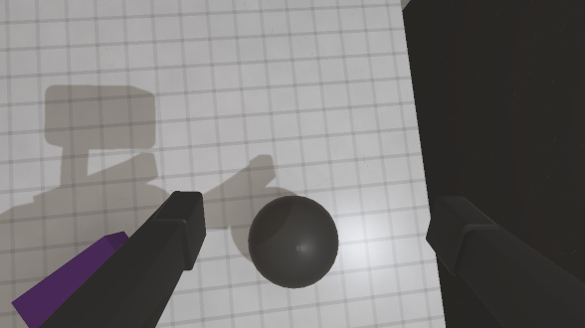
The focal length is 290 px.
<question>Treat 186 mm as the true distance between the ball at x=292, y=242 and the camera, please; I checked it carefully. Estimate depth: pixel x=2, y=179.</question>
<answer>About 234 mm.</answer>
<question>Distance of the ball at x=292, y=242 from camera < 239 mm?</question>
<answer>Yes.</answer>
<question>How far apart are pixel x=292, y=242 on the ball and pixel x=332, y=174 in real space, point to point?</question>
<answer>About 93 mm.</answer>
